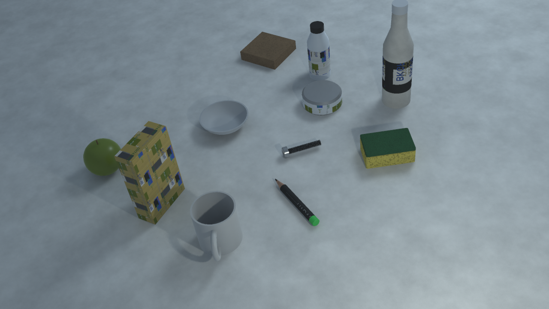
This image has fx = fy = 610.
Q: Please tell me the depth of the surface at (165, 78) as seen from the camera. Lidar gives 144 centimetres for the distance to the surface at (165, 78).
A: 144 centimetres
